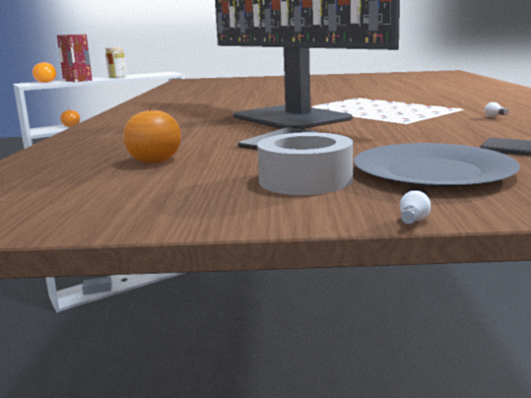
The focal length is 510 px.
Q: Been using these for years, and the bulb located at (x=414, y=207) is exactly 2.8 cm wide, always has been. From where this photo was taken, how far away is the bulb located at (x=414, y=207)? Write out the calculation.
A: True span = 2.8 cm (as stated)
Edges: (400, 207), (430, 207)
Apparent span = 430 - 400 = 30 px
Depth = focal length × true span / apparent span = 510 × 2.8 / 30 = 47.6 cm
